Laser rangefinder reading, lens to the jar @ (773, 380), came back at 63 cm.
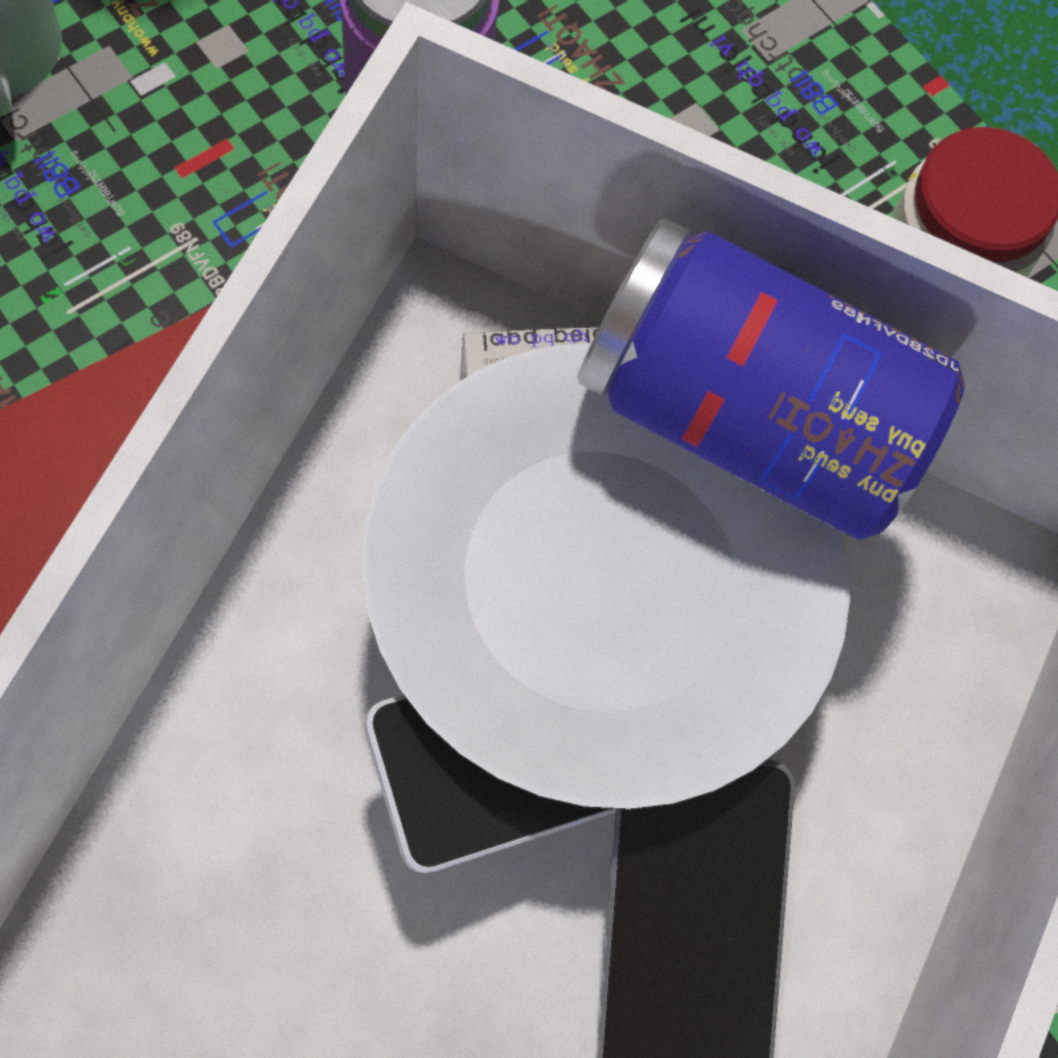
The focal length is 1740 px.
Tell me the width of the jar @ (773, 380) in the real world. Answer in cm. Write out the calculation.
Depth ≈ 63.0 cm (your figure)
Edges: (726, 470), (820, 289)
Span in the image = √((820 - 726)² + (470 - 289)²) = 204 px
Physical span = depth · span in the image / focal length = 63.0 · 204 / 1740 = 7.4 cm
